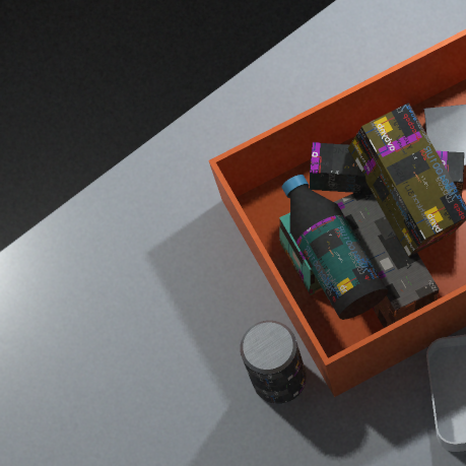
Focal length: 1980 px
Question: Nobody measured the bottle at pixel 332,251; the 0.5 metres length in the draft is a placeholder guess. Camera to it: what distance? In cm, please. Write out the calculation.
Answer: Actual size ≈ 18.2 cm
Edge pixels: (291, 179), (367, 310)
Apparent size = √((367 − 291)² + (310 − 179)²) = 151 px
Distance = focal length × actual size ÷ apparent size = 1980 × 18.2 ÷ 151 = 238.6 cm
